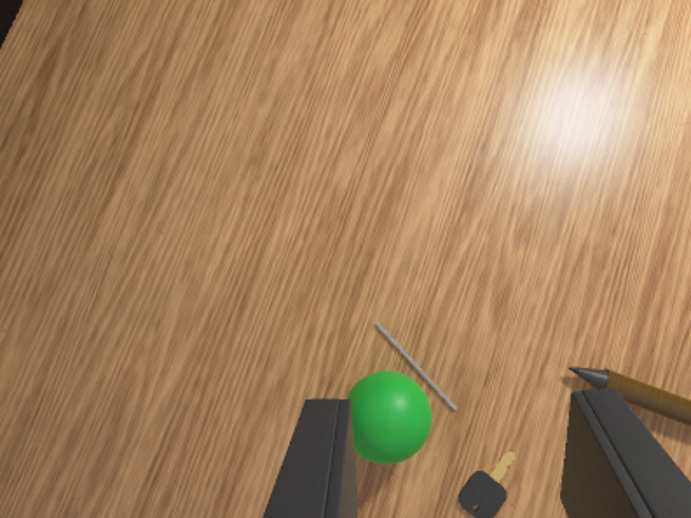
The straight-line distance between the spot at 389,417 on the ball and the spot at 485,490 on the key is 4 inches.
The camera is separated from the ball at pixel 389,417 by 12.2 inches.
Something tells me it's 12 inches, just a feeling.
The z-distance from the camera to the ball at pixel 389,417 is 12.2 inches.
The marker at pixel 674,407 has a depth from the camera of 13.4 inches.
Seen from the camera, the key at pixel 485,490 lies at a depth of 13.9 inches.
